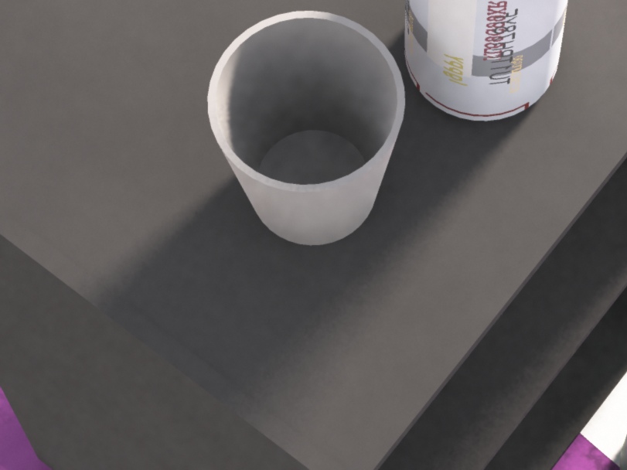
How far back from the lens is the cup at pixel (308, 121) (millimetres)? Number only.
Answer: 1015
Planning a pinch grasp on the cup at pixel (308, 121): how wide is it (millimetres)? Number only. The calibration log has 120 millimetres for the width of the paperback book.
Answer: 75
